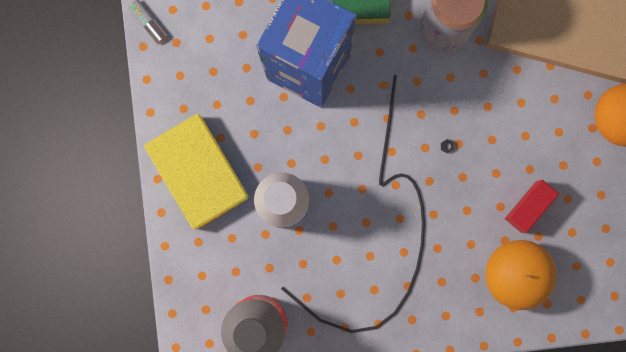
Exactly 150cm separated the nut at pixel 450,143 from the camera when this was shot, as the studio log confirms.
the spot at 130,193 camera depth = 260cm.
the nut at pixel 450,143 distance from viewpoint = 150cm.
